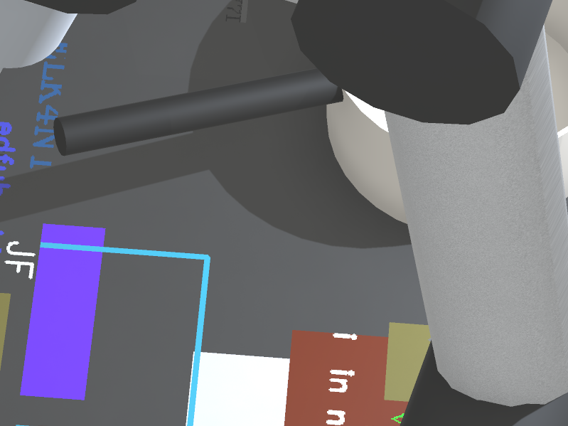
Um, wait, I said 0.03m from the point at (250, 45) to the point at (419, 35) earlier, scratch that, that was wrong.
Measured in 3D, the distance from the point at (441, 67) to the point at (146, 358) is 0.58m.
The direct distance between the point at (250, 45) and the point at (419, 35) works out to 0.67m.
